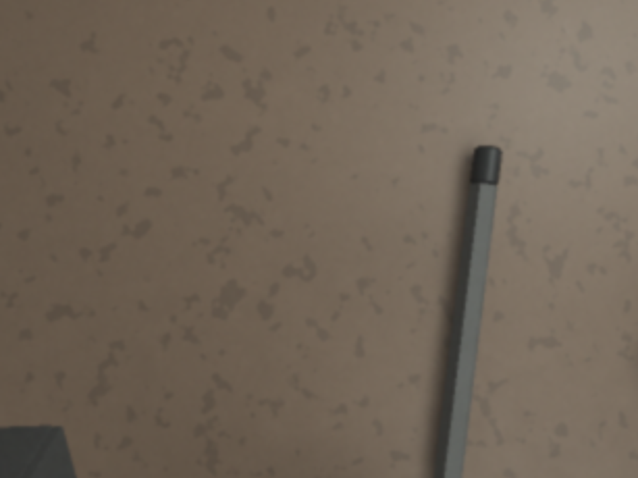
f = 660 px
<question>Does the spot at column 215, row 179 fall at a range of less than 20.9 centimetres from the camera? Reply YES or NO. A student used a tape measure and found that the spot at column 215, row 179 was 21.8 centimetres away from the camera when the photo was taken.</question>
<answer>NO</answer>
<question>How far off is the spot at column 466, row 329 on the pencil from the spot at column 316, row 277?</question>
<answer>approx. 5.2 centimetres</answer>
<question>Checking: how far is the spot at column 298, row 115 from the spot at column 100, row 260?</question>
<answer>approx. 7.9 centimetres</answer>
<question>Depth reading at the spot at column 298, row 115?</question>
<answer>approx. 22 centimetres</answer>
